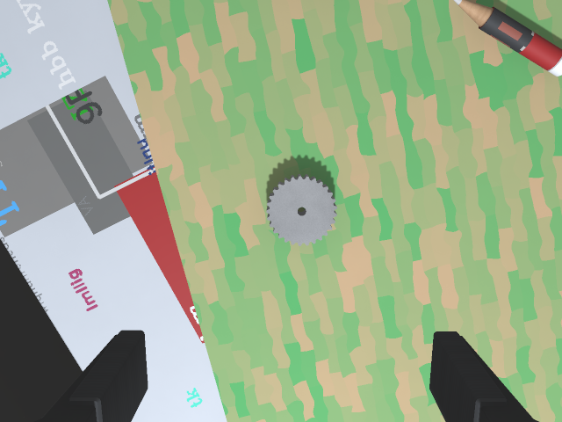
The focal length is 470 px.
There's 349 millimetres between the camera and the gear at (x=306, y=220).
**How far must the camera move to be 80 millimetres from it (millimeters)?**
269 millimetres

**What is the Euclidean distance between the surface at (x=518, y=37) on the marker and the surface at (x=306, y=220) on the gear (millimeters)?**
198 millimetres

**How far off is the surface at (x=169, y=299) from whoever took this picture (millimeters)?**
379 millimetres

